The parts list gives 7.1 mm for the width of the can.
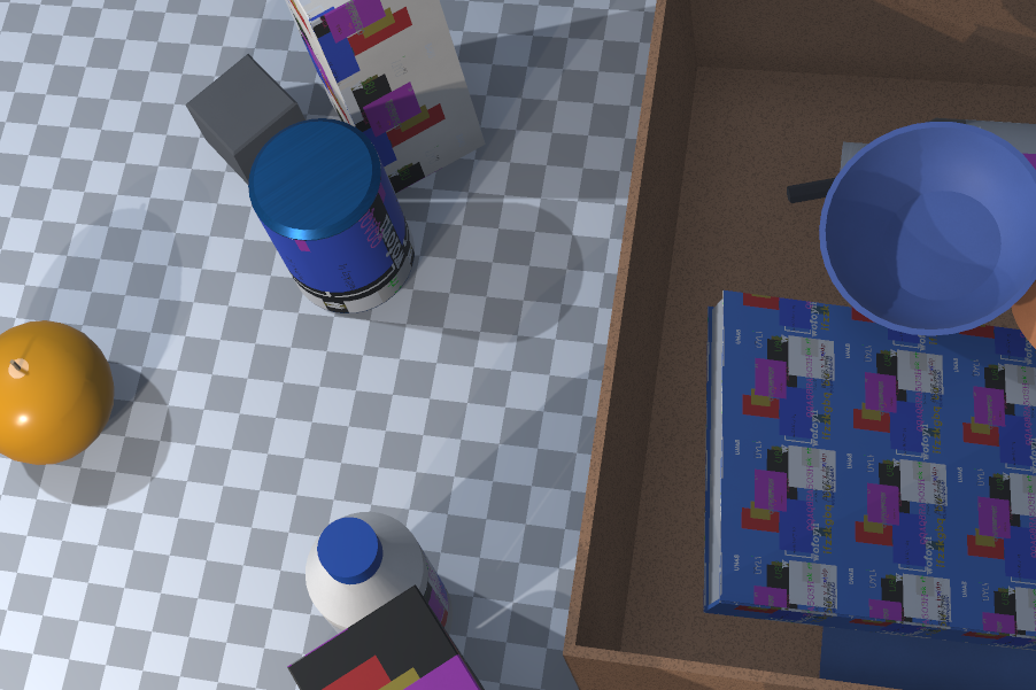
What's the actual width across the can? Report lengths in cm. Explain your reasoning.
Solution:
7.1 mm can't be right, so I'll go by the picture.
Distance from the camera: about 109.6 cm
Endpoints: (276, 248), (389, 183)
Apparent size = sqrt((389 - 276)^2 + (248 - 183)^2) = 130 px
Focal length: about 2020 px
Physical size = distance from the camera * apparent size / focal length = 109.6 * 130 / 2020 = 7.1 cm
